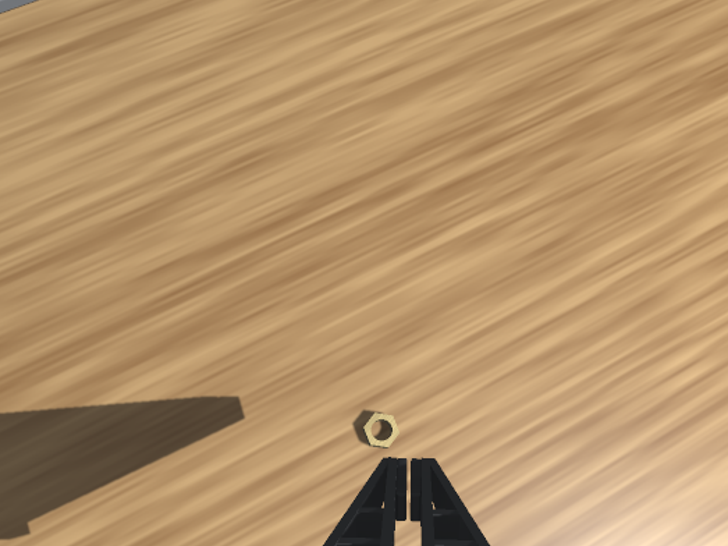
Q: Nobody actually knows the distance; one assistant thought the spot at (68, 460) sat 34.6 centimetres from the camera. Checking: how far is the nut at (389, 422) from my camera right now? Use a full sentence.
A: The camera is separated from the nut at (389, 422) by 24.4 centimetres.
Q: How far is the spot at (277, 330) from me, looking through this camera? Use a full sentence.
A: The spot at (277, 330) sits 25.4 centimetres from the camera.
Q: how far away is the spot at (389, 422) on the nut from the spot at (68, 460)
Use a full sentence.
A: Taking depth into account, the spot at (389, 422) on the nut and the spot at (68, 460) are 9.4 centimetres apart.
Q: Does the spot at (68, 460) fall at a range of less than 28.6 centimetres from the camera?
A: yep
